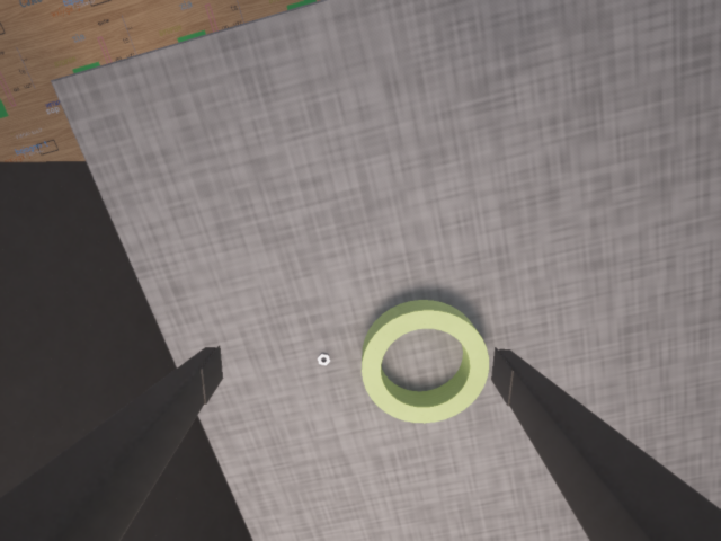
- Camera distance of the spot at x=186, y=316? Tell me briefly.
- The depth is 33.4 cm.
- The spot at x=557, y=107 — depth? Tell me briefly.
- Around 28.5 cm.
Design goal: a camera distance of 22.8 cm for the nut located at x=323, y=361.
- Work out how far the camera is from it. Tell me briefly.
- Maybe 34.4 cm.
